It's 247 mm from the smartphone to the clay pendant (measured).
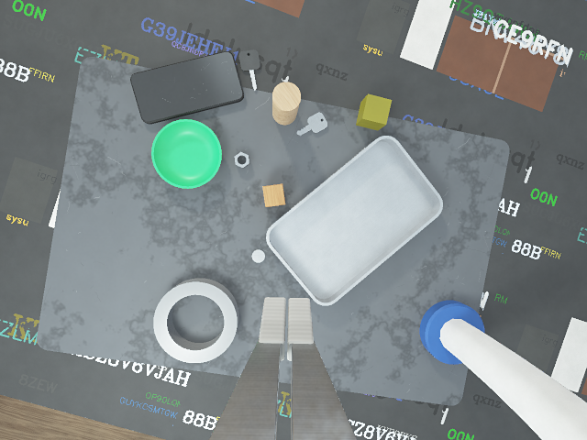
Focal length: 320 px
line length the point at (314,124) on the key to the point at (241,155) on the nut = 111 mm
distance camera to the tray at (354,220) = 462 mm
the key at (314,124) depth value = 452 mm
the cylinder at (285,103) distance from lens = 387 mm
